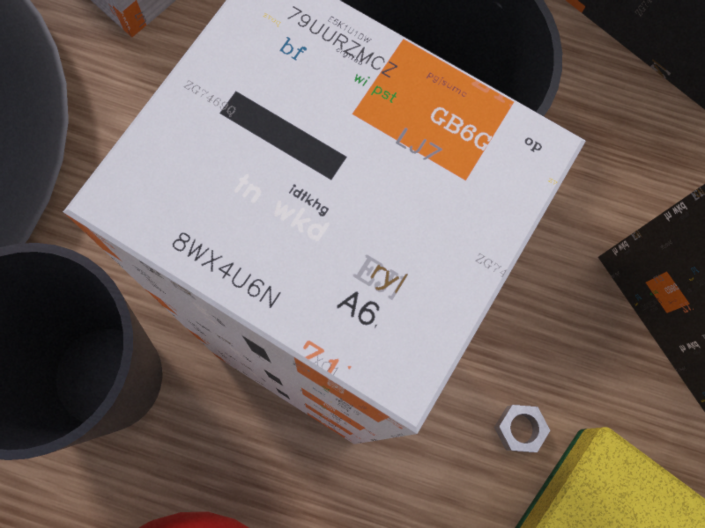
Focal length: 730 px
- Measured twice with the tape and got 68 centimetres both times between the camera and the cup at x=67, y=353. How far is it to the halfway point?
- 34 centimetres
